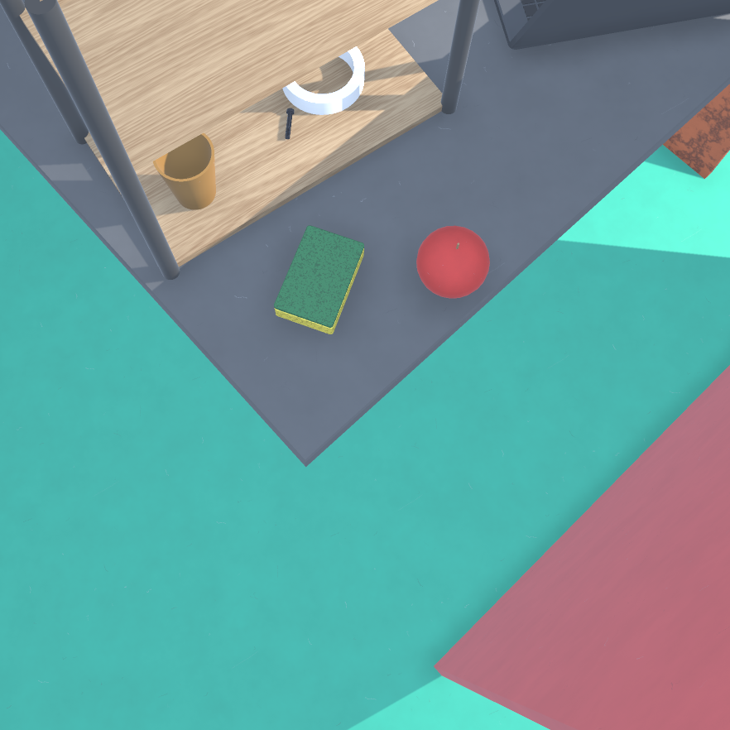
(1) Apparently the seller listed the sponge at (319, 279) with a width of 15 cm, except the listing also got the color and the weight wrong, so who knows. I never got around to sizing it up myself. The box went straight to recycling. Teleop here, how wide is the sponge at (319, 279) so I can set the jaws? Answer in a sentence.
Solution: For the sponge at (319, 279), the width is 7 cm.
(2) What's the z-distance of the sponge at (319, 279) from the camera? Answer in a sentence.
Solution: The z-distance from the camera to the sponge at (319, 279) is 93 cm.
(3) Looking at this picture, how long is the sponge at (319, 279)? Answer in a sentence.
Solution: The overall length of the sponge at (319, 279) works out to 11 cm.
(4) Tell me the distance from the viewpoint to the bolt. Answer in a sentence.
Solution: Relative to the camera, the bolt sits at a depth of 101 cm.
